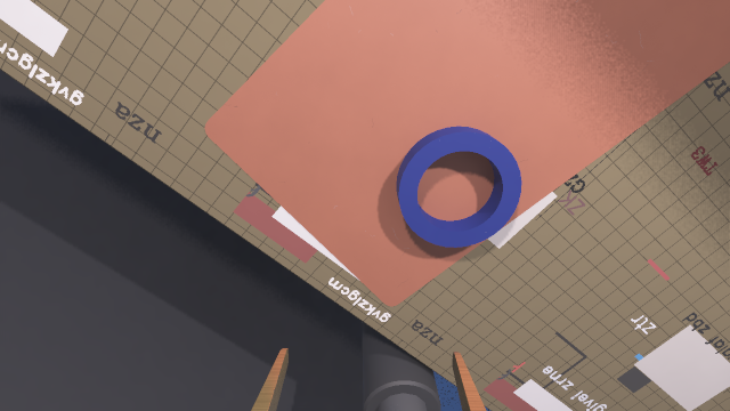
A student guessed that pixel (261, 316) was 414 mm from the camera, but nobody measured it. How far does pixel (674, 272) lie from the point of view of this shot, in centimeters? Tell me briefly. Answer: Somewhere near 41.6 centimetres.
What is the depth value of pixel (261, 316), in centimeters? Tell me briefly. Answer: Roughly 84.7 centimetres.
